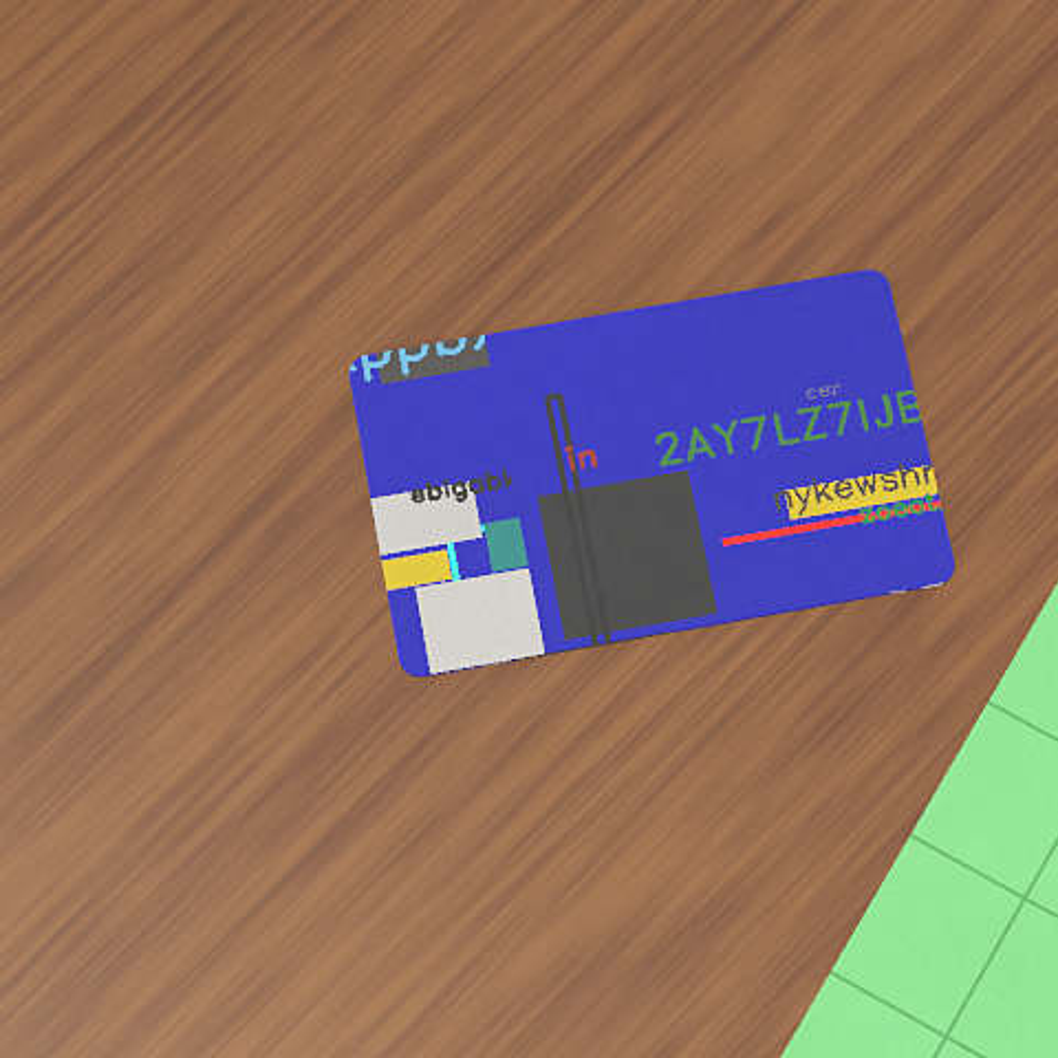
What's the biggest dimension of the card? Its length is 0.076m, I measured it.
No need to estimate: it's 0.076m.
